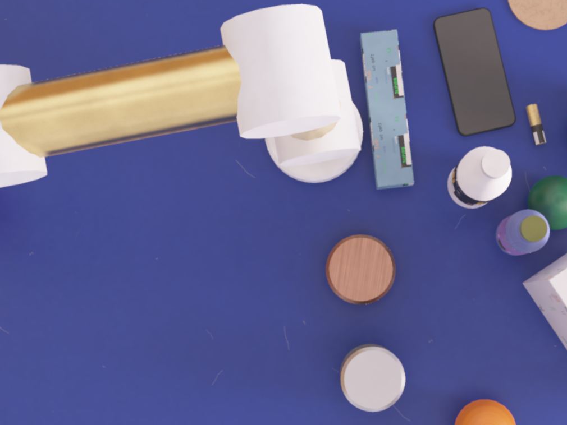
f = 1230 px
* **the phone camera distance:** 1.54 metres
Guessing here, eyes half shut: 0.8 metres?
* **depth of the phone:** 1.54 metres
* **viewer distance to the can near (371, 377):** 1.41 metres
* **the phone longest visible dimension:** 0.15 metres
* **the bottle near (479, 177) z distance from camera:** 1.36 metres
